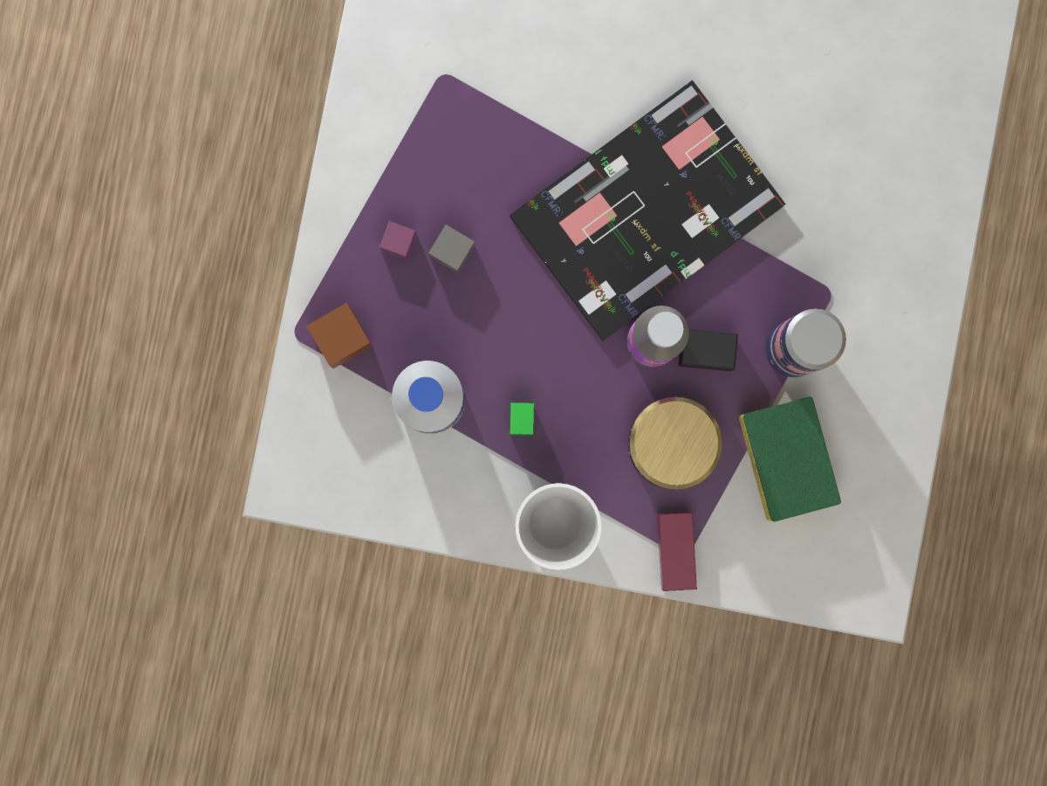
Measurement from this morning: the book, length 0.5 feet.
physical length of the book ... 0.5 feet.
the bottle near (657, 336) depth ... 3.8 feet.
